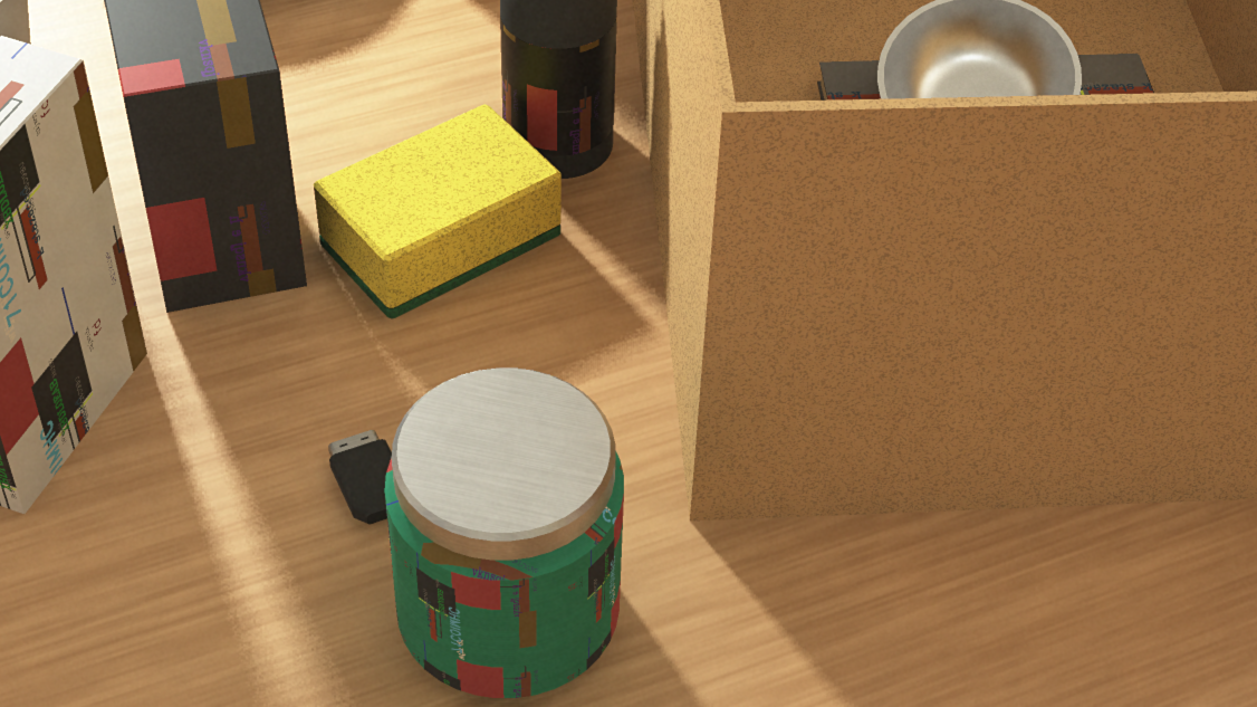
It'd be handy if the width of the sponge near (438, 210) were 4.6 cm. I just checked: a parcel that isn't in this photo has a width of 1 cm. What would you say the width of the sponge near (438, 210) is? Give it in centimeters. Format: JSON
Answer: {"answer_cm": 7}
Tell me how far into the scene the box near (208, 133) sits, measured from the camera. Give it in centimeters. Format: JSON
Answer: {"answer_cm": 82.5}
